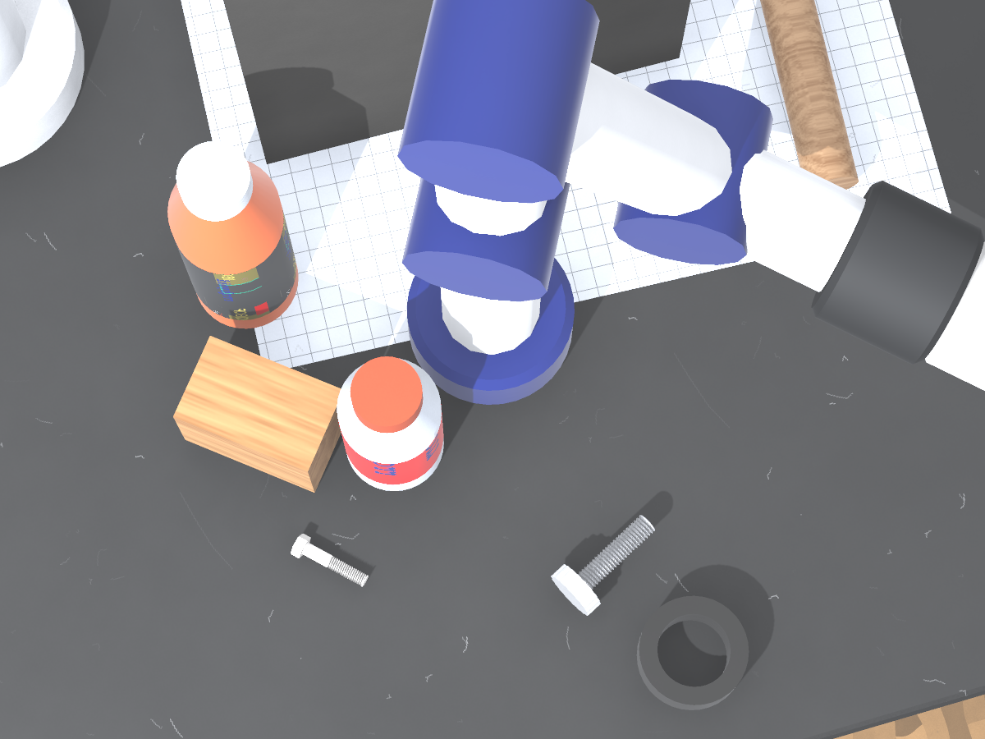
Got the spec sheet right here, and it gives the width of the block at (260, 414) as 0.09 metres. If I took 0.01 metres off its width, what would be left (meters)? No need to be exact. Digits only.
0.08
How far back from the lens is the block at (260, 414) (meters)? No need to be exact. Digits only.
1.42
